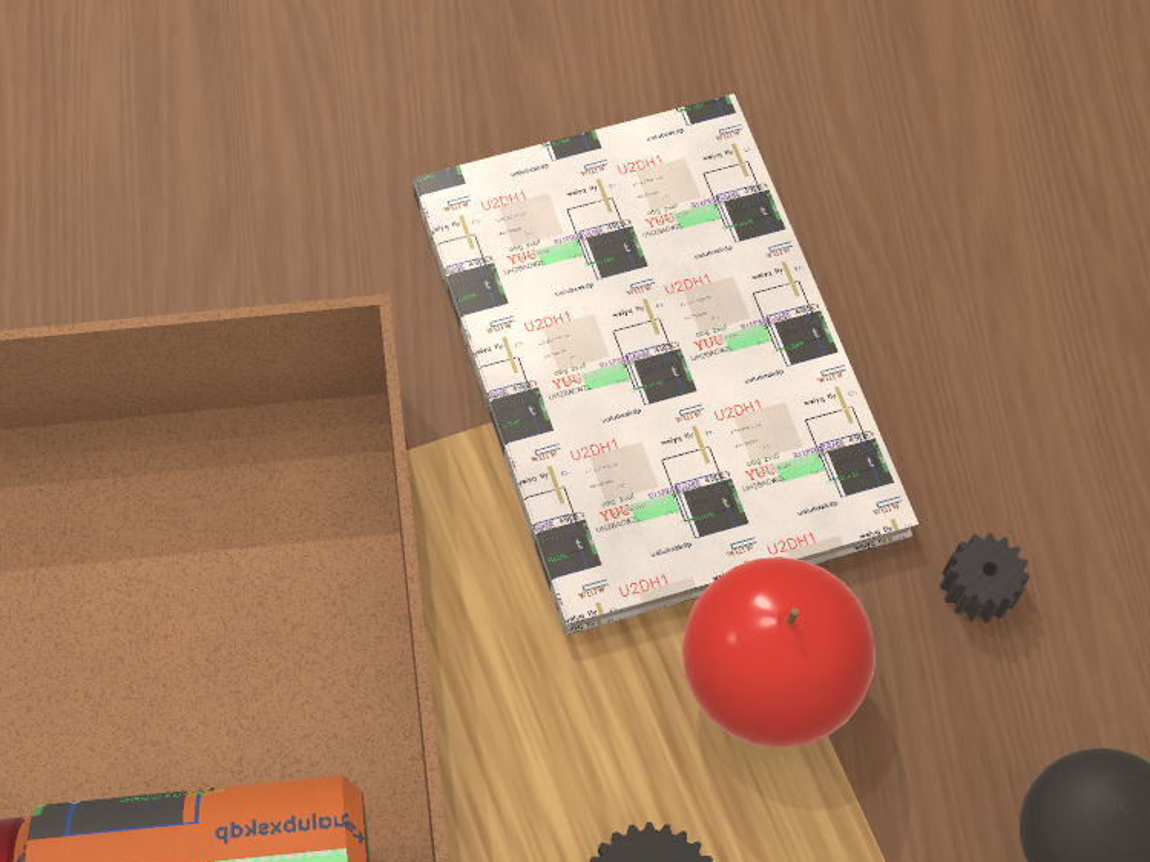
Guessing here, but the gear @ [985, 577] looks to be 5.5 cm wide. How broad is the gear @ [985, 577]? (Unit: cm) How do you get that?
Depth: about 76.6 cm
Edges: (951, 555), (1017, 600)
Size in pixels = sqrt((1017 - 951)^2 + (600 - 555)^2) = 80 px
Focal length: about 2050 px
Physical size = depth * size in pixels / focal length = 76.6 * 80 / 2050 = 3.0 cm
